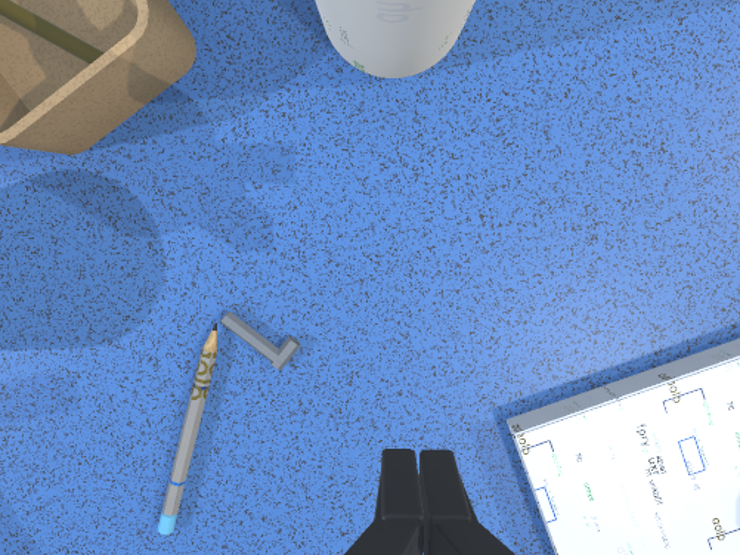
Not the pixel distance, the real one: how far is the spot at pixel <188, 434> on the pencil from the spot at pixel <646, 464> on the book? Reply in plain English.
221 mm or so.
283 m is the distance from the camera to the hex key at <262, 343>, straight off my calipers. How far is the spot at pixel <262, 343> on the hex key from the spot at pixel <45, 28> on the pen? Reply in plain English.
Roughly 173 mm.
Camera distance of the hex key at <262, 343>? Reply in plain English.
I think there's been a mix-up: it looks like 283 mm, not 283 m.
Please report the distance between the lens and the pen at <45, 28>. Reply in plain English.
261 mm, roughly.
